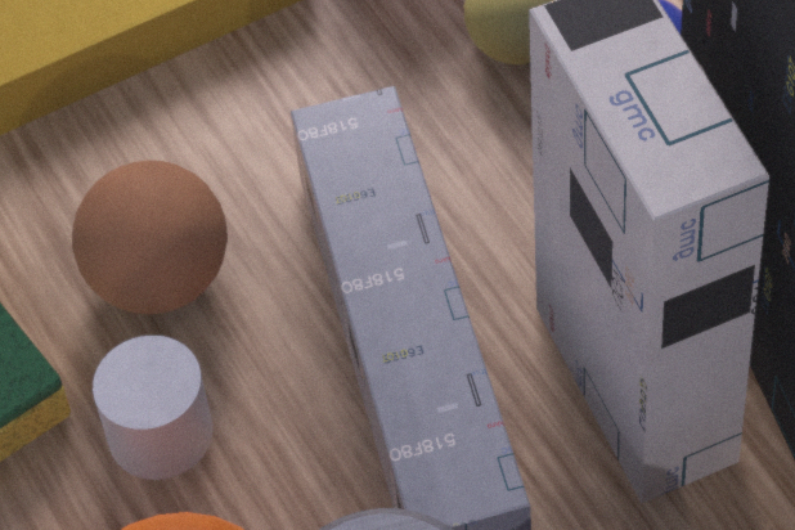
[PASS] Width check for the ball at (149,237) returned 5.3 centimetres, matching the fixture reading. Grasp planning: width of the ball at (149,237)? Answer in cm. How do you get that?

True size = 5.3 cm, as given
So the width is 5.3 cm.
